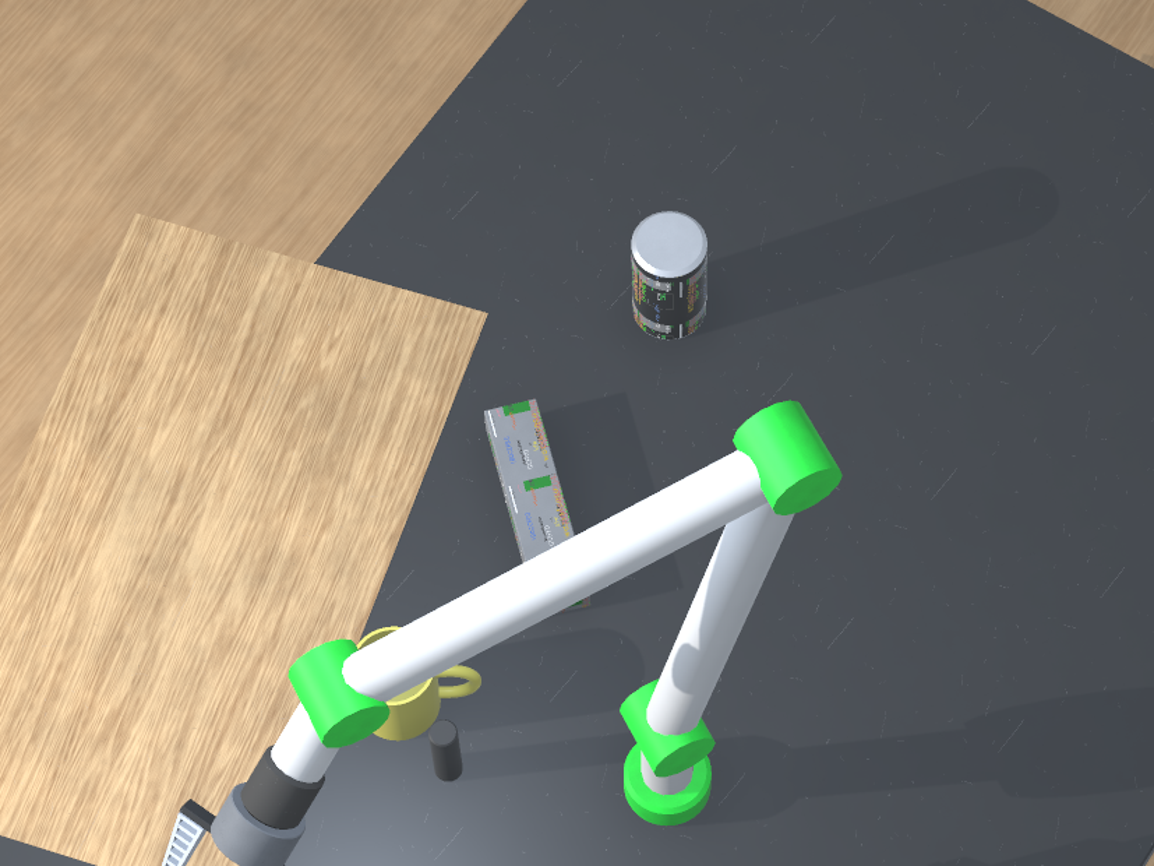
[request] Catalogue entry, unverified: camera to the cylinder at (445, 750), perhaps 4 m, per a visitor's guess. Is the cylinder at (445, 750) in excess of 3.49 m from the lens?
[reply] Nope
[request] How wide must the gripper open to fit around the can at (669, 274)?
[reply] Roughly 0.06 m
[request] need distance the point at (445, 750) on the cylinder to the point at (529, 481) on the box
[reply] Roughly 0.27 m
